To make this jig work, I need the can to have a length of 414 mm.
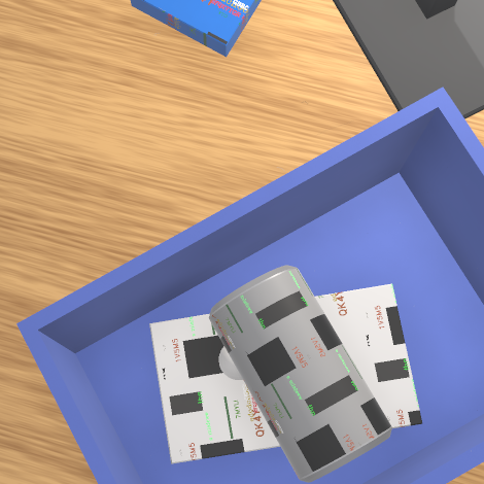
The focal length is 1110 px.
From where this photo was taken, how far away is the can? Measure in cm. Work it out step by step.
Physical span ≈ 12.0 cm
Edges: (248, 283), (349, 460)
Span in the image = √((349 − 248)² + (460 − 283)²) = 204 px
Distance = focal length × physical span ÷ span in the image = 1110 × 12.0 ÷ 204 = 65.3 cm
